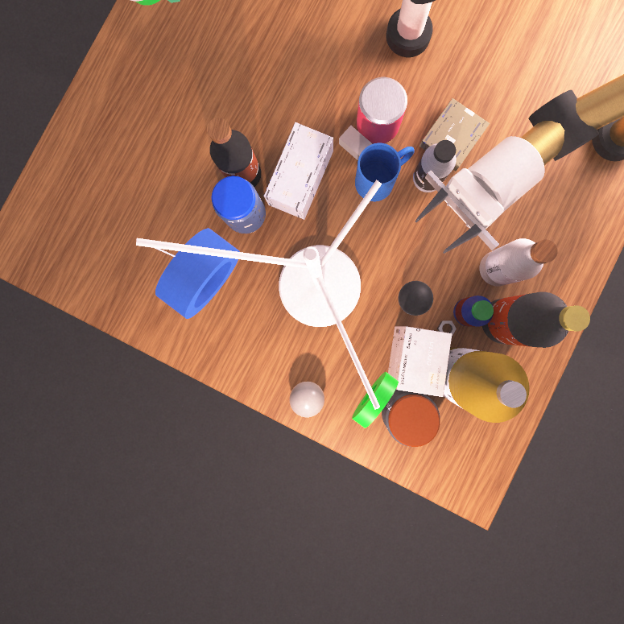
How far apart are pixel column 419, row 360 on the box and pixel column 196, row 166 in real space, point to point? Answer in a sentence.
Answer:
From pixel column 419, row 360 on the box to pixel column 196, row 166 it is 50.1 cm.
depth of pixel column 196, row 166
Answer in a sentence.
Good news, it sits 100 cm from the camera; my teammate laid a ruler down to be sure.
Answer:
The distance from the camera to pixel column 196, row 166 is 100 cm.
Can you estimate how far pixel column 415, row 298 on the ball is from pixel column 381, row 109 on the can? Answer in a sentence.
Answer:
From pixel column 381, row 109 on the can to pixel column 415, row 298 on the ball it is 28.9 cm.
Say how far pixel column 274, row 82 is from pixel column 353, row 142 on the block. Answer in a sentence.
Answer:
Pixel column 353, row 142 on the block and pixel column 274, row 82 are 17.6 cm apart.
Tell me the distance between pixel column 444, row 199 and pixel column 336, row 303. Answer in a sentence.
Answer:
In the real scene, pixel column 444, row 199 and pixel column 336, row 303 are separated by 33.3 cm, point to point.
